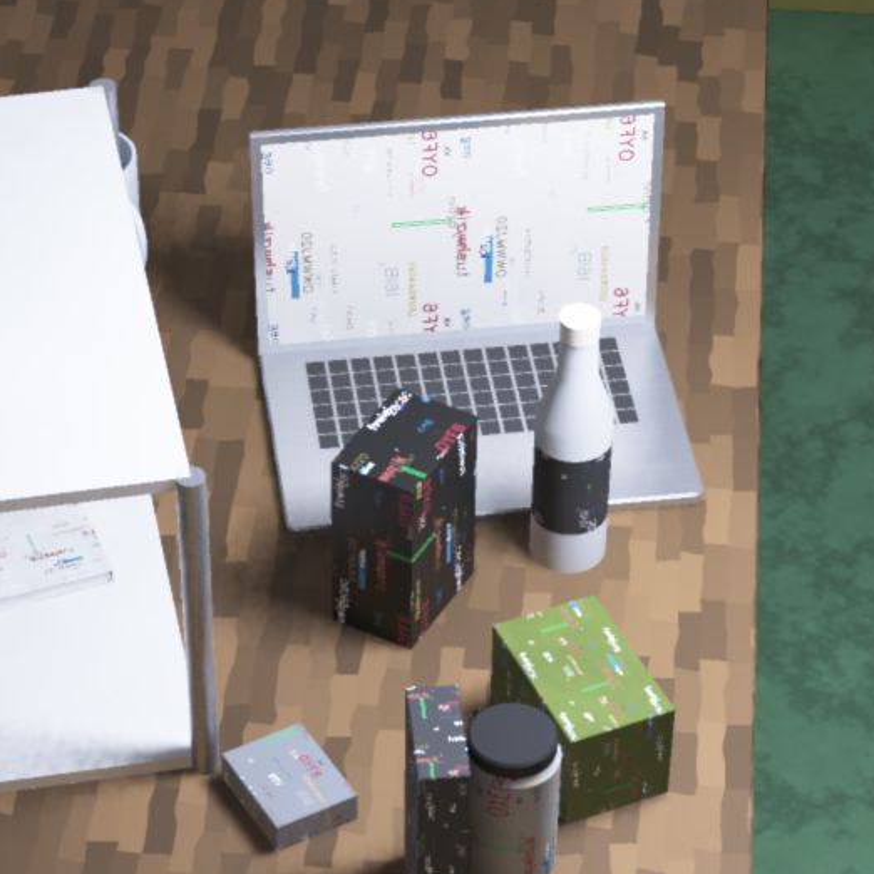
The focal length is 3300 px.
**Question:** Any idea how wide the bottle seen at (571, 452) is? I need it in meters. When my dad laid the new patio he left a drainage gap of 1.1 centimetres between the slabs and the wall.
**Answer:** About 0.06 m.

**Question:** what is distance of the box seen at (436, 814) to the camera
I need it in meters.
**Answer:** About 2.23 m.

